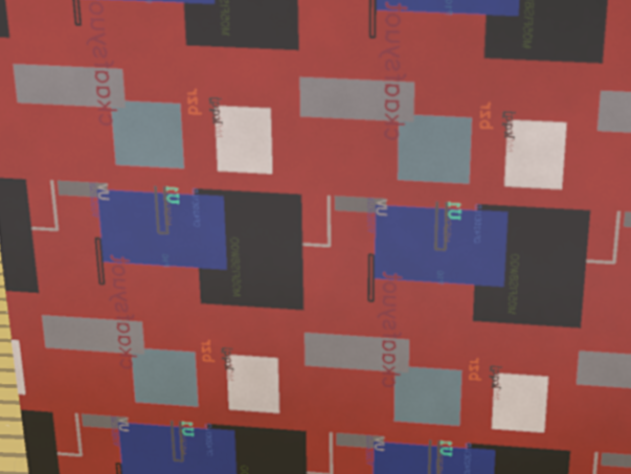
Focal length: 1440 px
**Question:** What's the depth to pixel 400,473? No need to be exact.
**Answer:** 0.45m or so.

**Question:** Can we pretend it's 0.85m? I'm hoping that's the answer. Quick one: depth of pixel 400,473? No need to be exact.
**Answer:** Pixel 400,473 sits about 0.45m away.

